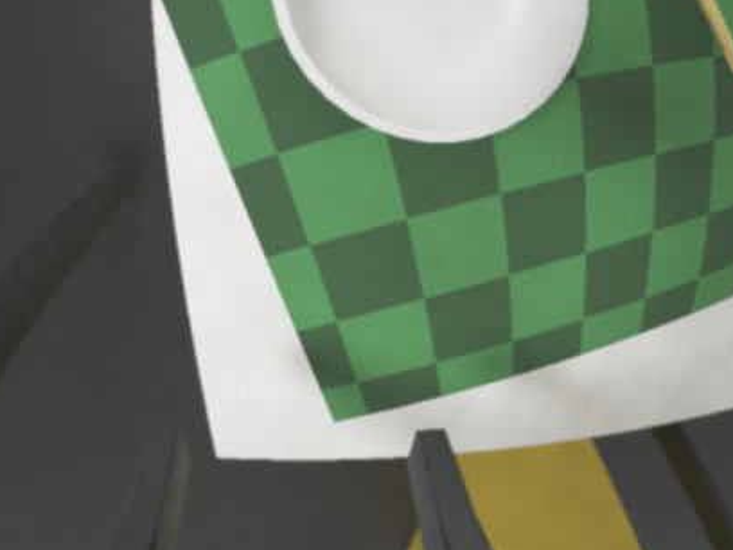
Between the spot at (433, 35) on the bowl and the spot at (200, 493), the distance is 176 cm.
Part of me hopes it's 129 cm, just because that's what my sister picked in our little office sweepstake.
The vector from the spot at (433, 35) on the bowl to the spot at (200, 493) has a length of 176 cm.
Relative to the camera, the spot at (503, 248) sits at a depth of 18 cm.
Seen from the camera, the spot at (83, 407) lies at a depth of 125 cm.
